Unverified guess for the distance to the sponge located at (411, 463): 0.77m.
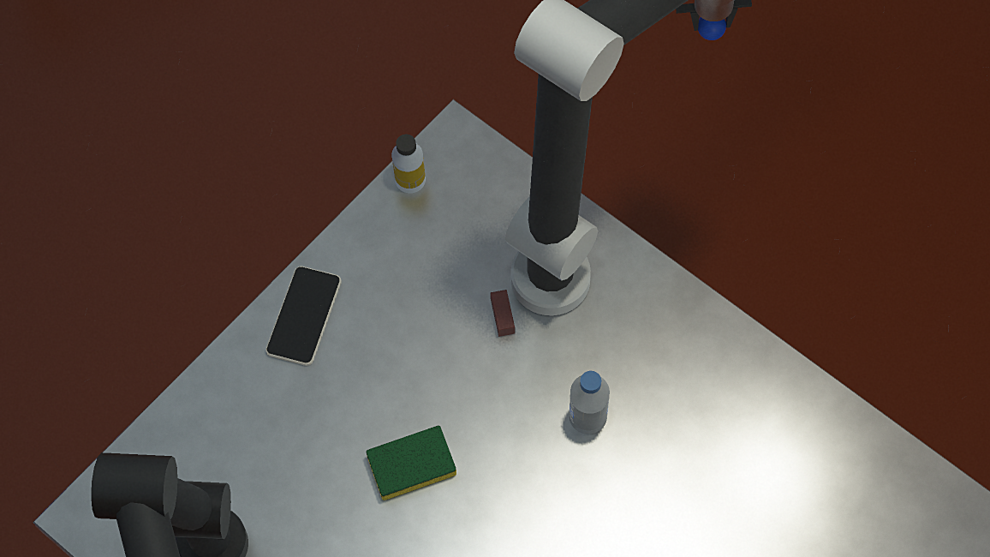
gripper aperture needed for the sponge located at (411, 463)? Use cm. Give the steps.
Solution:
Depth ~ 266.4 cm
Edge pixels: (403, 438), (420, 486)
Apparent size = sqrt((420 - 403)**2 + (486 - 438)**2) = 51 px
Focal length ~ 1840 px
True size = depth * apparent size / focal length = 266.4 * 51 / 1840 = 7.4 cm
